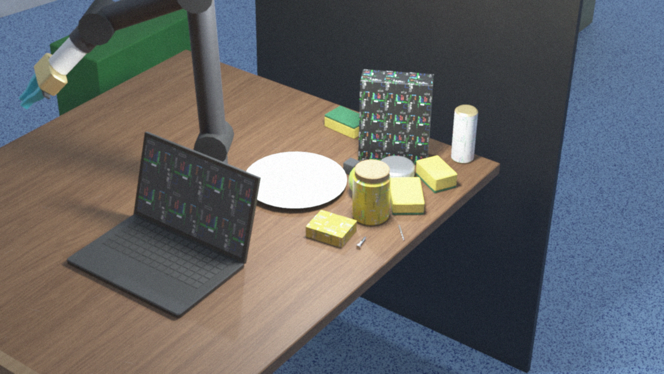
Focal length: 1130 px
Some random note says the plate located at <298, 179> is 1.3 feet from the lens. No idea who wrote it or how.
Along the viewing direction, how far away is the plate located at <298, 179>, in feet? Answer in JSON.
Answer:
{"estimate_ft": 8.5}
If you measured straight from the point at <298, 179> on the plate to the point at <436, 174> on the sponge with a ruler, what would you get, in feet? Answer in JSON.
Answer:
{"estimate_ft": 1}
